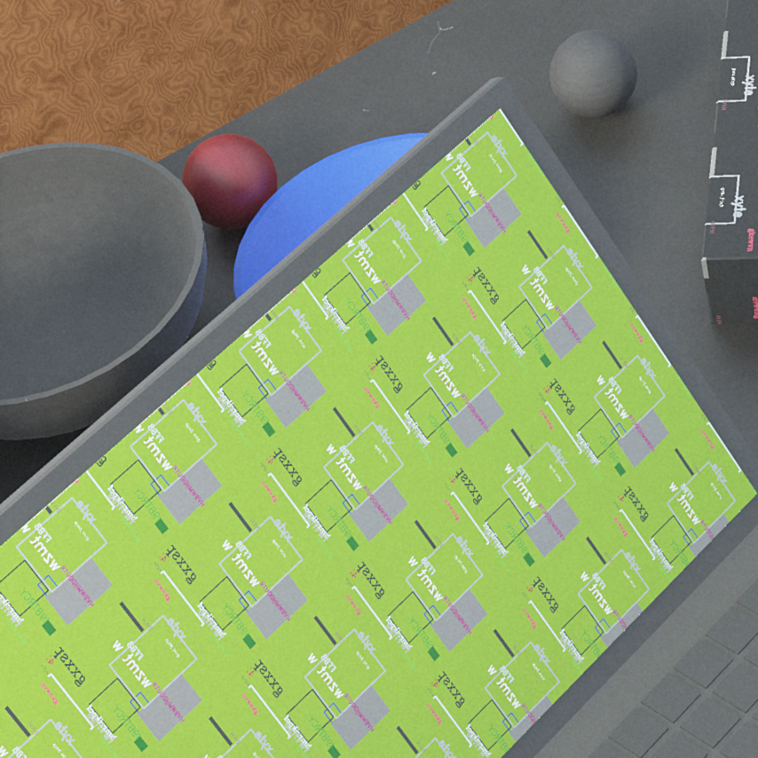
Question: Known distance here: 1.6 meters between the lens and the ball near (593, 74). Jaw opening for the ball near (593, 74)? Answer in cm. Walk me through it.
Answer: Distance = 160.0 cm (your figure)
Endpoints: (562, 104), (624, 43)
Size in the image = √((624 - 562)² + (104 - 43)²) = 87 px
Focal length ≈ 2740 px
Physical size = distance × size in the image / focal length = 160.0 × 87 / 2740 = 5.1 cm
